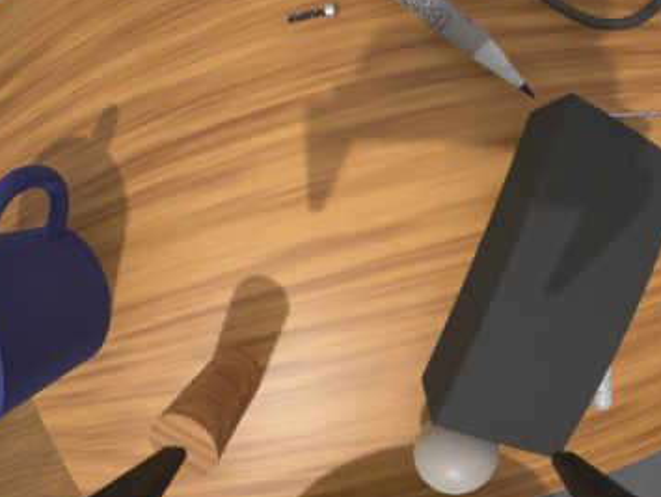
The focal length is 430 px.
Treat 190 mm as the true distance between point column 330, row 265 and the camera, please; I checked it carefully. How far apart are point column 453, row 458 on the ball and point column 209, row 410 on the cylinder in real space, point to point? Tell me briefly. 101 mm
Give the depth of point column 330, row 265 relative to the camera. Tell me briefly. According to the information above, 190 mm.
